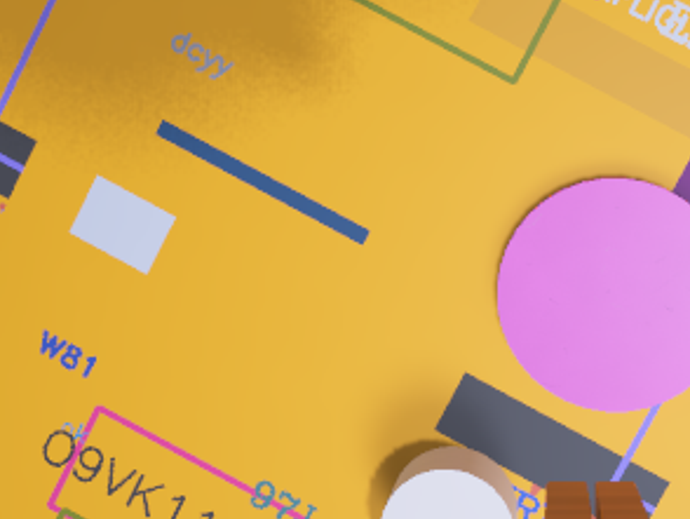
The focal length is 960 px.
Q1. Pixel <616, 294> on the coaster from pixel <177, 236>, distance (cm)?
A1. about 16.6 cm

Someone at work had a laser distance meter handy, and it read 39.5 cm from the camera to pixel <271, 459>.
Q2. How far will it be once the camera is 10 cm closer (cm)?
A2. 29.5 cm

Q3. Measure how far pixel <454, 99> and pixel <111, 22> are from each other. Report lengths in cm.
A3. about 13.4 cm

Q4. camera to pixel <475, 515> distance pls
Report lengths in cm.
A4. about 35.8 cm

